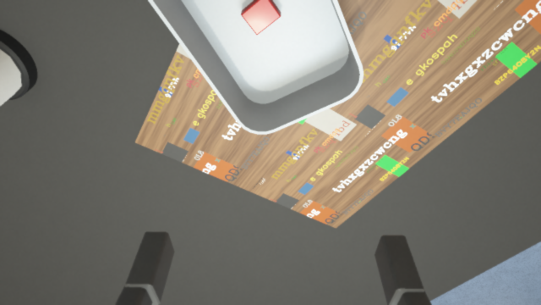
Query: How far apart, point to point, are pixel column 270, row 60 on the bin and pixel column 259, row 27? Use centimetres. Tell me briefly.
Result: Roughly 5 centimeters.
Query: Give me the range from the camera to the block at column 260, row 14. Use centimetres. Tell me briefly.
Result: Depth: 34.2 centimeters.
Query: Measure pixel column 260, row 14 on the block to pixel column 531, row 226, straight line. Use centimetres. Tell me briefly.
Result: Estimated: 62.8 centimeters.
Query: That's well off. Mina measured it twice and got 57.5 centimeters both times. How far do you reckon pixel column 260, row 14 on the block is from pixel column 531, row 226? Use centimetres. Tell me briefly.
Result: 57.5 centimeters
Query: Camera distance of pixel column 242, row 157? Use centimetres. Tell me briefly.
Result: 45.4 centimeters from the camera.
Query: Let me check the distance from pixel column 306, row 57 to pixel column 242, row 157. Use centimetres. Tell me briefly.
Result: Straight line: 16.8 centimeters.
